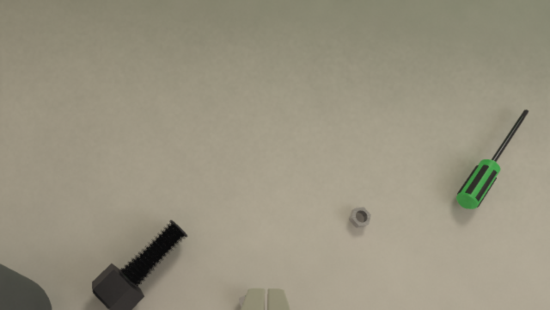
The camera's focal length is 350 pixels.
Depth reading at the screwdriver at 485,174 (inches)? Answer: 10.6 in.
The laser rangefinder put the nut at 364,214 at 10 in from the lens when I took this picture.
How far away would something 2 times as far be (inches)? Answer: 20 in.
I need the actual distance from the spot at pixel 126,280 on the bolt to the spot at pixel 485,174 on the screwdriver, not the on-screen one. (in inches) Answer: 10.1 in.
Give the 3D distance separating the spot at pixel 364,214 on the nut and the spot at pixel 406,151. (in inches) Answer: 2.6 in.
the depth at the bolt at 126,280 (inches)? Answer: 8 in.
